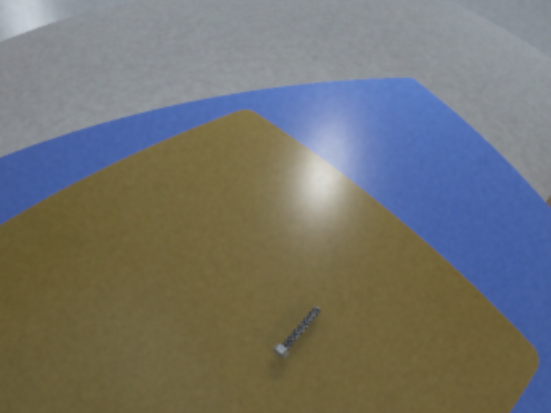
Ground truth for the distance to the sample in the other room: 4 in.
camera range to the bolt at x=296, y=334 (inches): 9.1
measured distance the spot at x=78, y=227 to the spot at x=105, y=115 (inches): 63.9
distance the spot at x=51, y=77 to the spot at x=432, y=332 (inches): 106.9
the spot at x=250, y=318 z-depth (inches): 9.6
